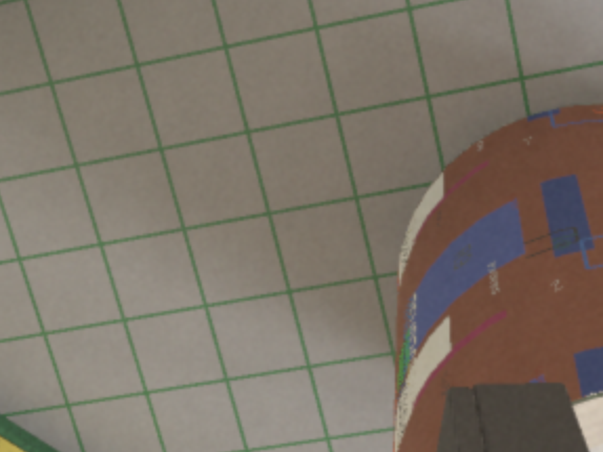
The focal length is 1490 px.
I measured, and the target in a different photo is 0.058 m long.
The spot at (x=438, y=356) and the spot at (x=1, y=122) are 0.112 m apart.
